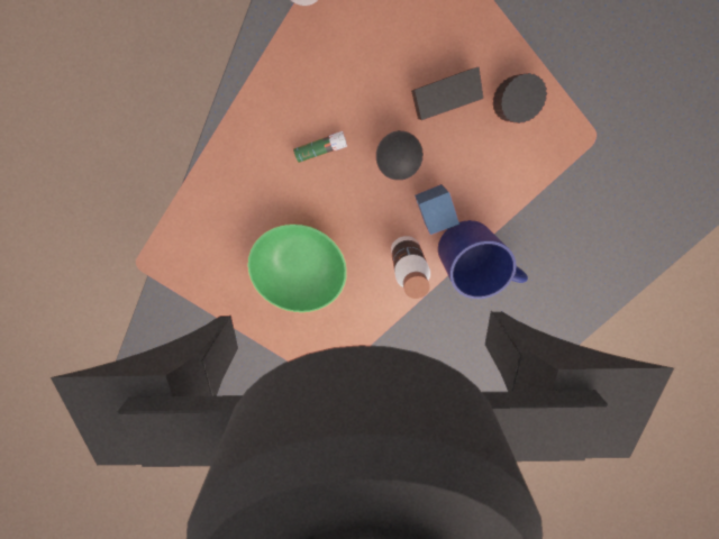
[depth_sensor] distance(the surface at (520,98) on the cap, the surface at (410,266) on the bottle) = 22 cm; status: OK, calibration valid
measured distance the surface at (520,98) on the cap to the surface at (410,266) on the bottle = 22 cm
